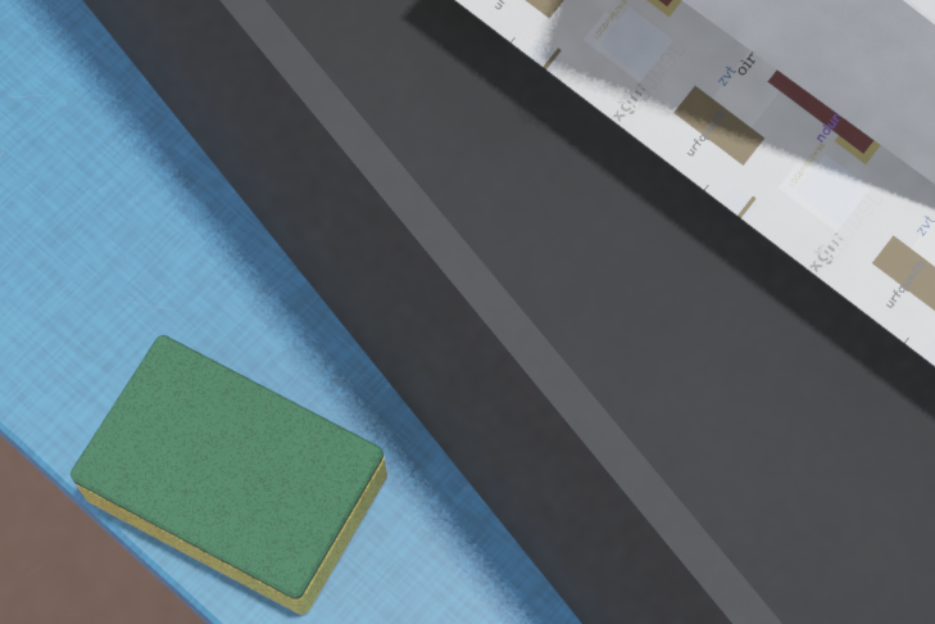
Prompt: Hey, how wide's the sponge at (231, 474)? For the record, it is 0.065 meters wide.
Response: 0.065 meters.

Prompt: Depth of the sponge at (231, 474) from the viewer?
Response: Roughly 0.826 meters.

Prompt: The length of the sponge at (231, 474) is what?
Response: Roughly 0.099 meters.

